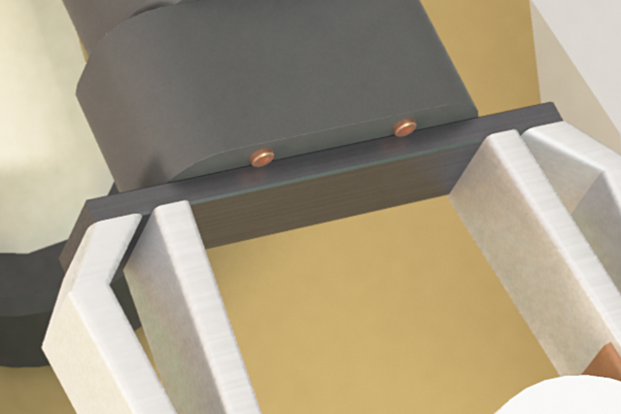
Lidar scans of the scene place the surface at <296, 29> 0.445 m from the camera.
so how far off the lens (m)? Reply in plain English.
That's 0.445 m.
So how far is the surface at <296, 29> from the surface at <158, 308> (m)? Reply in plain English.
Straight line: 0.05 m.
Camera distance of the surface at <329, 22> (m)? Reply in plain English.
That's 0.448 m.
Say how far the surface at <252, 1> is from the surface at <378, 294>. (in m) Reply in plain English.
It comes to 0.214 m.
